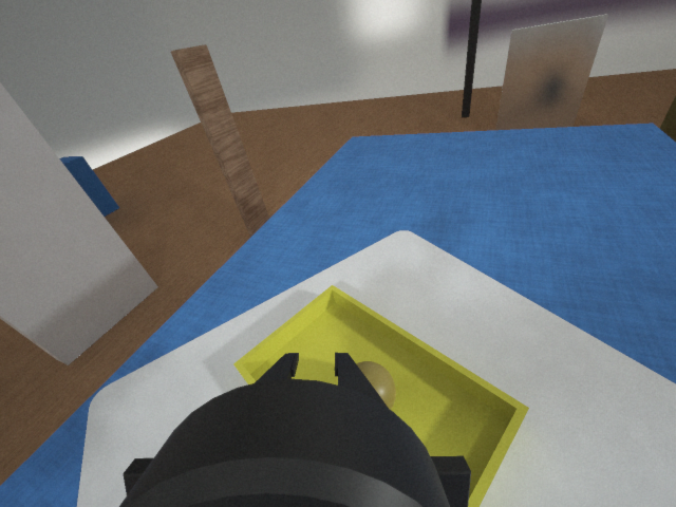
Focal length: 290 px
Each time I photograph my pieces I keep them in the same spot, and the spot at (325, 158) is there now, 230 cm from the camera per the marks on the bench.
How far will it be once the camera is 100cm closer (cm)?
That comes to 130cm.

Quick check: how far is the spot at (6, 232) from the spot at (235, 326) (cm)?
The 3D distance between the spot at (6, 232) and the spot at (235, 326) comes to 109.8cm.

